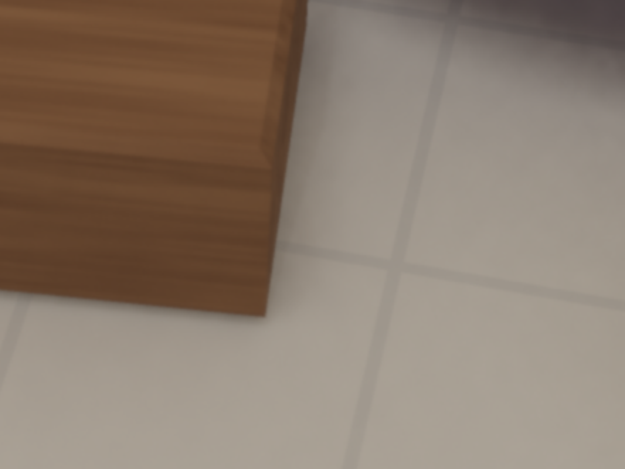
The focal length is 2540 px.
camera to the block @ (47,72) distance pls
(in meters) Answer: 0.242 meters
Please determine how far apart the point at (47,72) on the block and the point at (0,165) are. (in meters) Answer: 0.01 meters
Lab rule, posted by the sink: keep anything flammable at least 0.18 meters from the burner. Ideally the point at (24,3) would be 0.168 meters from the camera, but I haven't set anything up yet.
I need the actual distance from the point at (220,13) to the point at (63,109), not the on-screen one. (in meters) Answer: 0.02 meters
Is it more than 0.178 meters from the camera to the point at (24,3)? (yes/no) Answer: Yes
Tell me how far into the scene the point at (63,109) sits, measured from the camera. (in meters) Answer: 0.239 meters
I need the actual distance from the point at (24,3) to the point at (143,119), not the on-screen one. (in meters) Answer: 0.019 meters
